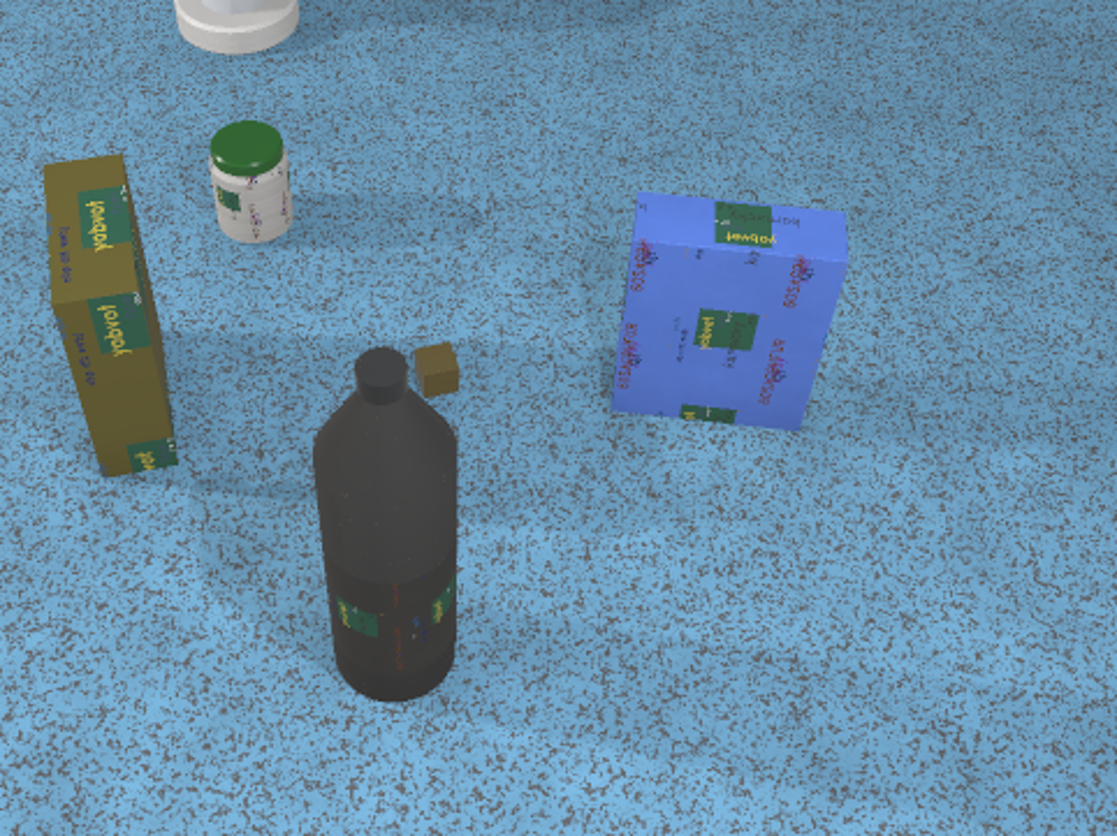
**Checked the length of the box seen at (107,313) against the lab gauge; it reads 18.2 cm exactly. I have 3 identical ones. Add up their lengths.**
It works out to 54.6 cm.

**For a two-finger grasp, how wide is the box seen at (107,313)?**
4.9 cm

